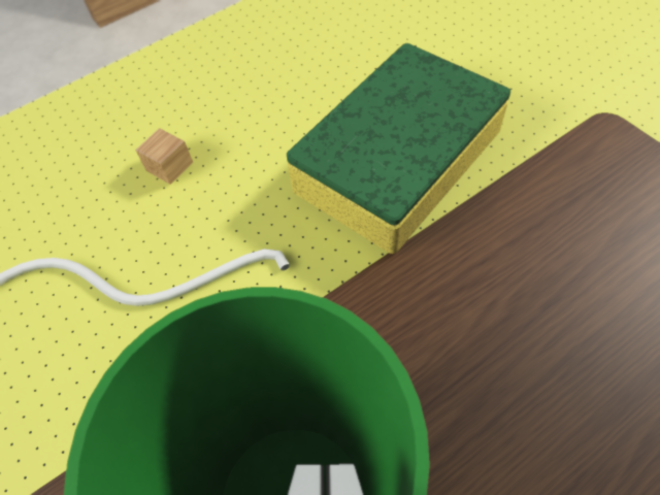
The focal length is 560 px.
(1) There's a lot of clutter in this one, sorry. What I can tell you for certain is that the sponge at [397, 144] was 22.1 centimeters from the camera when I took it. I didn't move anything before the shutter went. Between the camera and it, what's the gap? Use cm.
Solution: 22.1 centimeters
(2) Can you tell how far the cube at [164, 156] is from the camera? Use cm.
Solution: around 24.2 centimeters
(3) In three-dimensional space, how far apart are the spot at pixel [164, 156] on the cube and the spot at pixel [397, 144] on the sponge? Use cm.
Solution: around 10.1 centimeters
